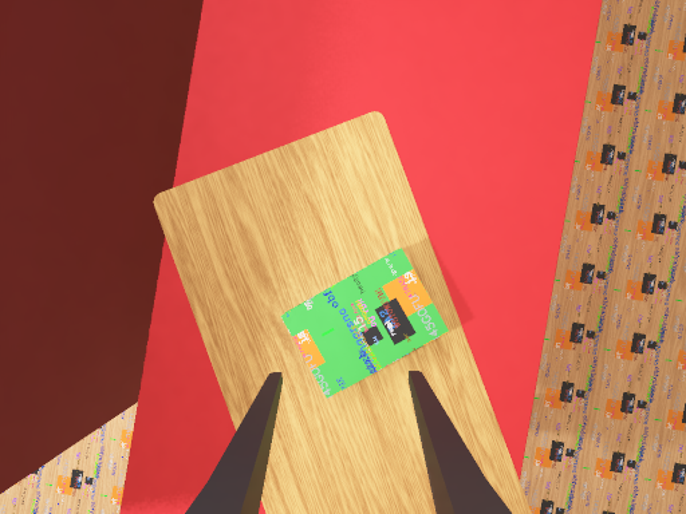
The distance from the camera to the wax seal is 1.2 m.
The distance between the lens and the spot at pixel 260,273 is 0.46 m.
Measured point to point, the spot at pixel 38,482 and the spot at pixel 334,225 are 1.52 m apart.
